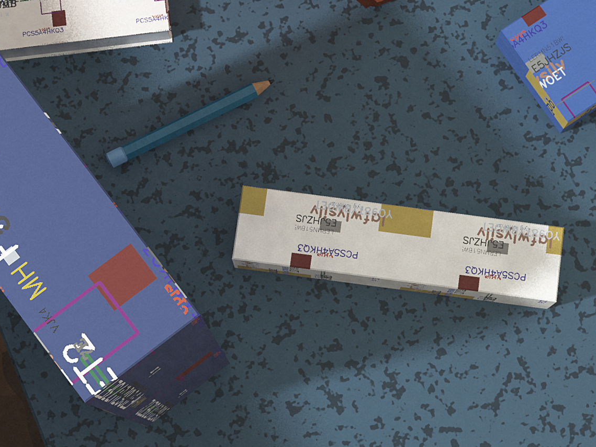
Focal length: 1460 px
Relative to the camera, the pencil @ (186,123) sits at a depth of 90.4 cm.
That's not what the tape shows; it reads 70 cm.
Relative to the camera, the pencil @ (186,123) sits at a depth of 70 cm.
